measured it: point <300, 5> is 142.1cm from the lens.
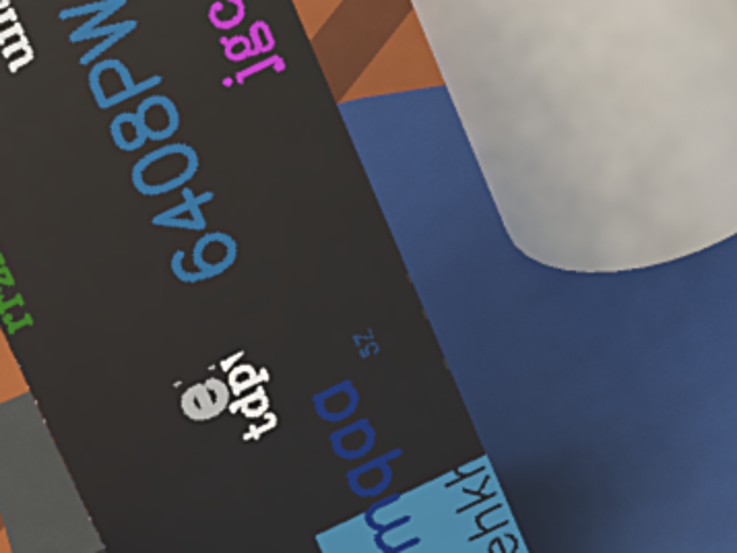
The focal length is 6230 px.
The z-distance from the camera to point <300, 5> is 142.1cm.
